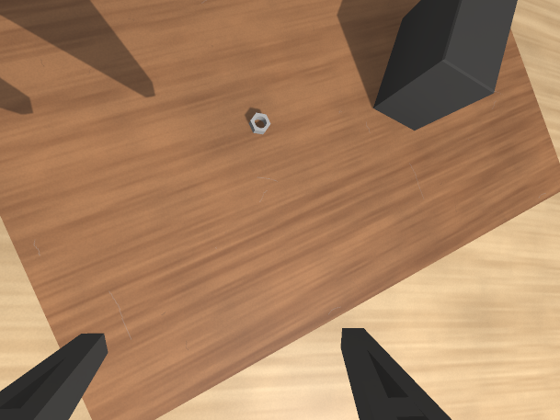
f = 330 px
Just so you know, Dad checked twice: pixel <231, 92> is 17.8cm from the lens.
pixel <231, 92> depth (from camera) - 17.8cm.
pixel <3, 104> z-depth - 14.8cm.
